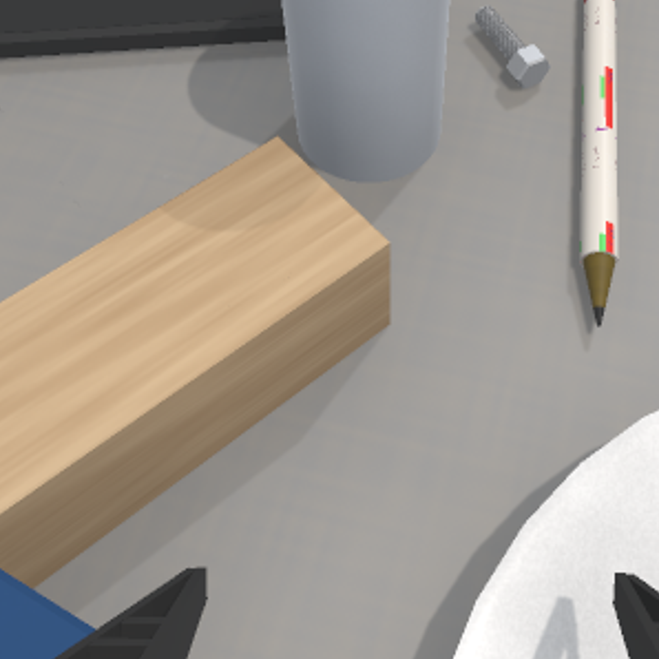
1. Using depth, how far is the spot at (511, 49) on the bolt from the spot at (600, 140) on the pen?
About 3.8 cm
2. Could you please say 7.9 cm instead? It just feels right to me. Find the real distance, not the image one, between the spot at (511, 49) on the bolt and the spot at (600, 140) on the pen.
About 3.8 cm
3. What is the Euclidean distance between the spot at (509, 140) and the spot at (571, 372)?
About 6.8 cm
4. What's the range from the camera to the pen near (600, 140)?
About 22.3 cm
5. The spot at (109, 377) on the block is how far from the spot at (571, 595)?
About 8.9 cm
